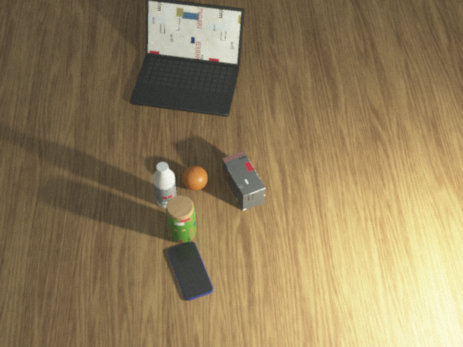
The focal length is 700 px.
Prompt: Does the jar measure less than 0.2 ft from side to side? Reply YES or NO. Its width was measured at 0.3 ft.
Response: NO.

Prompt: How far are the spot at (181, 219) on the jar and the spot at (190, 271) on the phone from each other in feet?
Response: Approx. 0.6 ft.

